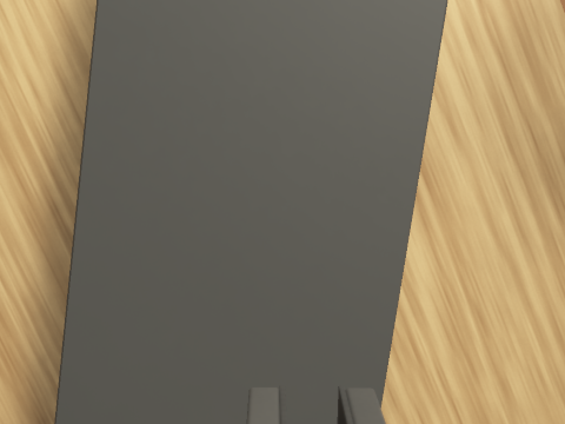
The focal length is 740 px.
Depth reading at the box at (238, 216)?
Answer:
About 25.8 centimeters.
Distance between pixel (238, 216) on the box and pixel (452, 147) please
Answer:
About 8.8 centimeters.
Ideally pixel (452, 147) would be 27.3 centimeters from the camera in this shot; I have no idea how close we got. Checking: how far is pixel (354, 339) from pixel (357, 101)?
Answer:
About 8.4 centimeters.
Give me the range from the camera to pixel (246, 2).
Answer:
About 25 centimeters.
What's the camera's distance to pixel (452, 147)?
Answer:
About 28.2 centimeters.
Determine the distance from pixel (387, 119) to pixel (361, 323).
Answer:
About 7.2 centimeters.
